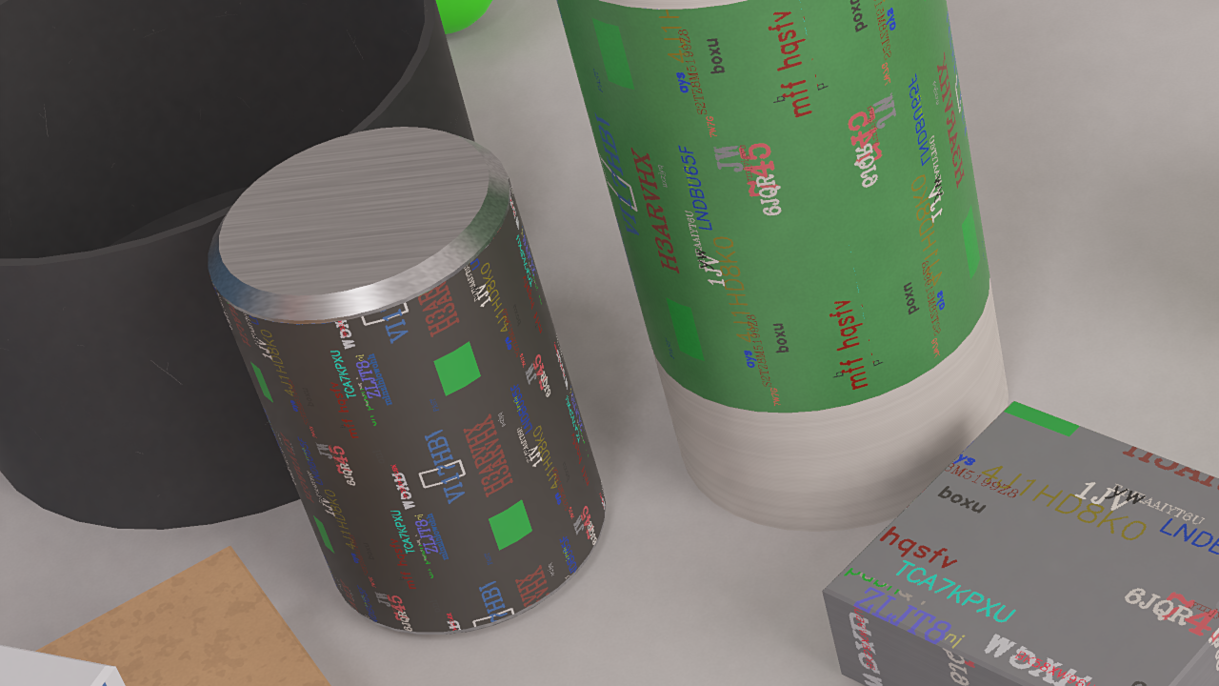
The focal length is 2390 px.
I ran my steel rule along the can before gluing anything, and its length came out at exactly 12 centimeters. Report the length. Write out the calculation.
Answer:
Physical span = 12.0 cm (as stated)
No estimate is needed, so the answer is 12.0 cm.
